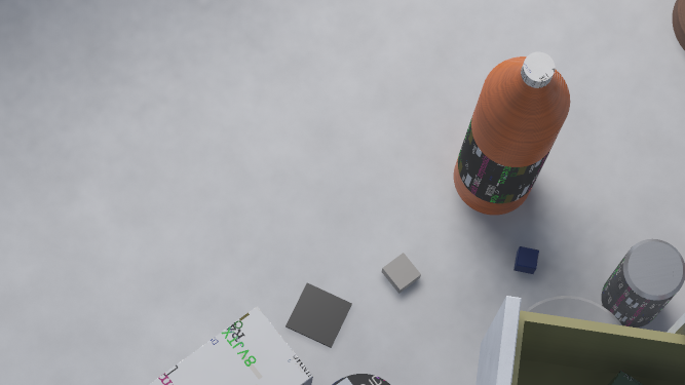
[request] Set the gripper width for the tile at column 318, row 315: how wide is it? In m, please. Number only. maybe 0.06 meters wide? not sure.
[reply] 0.05
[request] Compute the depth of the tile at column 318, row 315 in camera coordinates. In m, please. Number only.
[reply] 1.9
